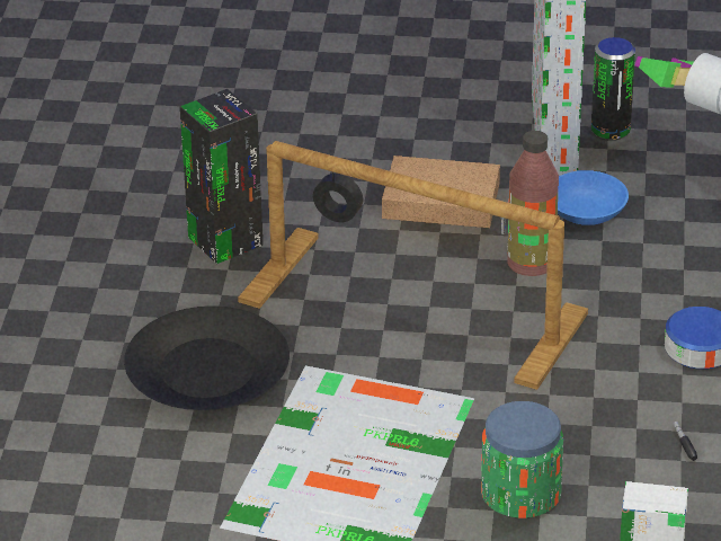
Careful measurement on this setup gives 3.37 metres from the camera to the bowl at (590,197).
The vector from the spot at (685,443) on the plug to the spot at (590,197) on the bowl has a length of 0.5 metres.
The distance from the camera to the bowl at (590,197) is 3.37 metres.
